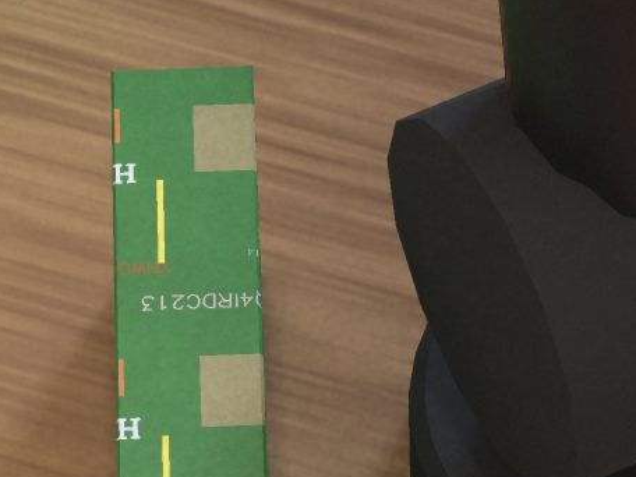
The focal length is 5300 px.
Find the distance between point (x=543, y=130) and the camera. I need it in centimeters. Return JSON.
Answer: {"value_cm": 123}
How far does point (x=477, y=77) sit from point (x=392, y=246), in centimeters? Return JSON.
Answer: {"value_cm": 6}
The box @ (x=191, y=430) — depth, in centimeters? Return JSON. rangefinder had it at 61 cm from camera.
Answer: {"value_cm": 61}
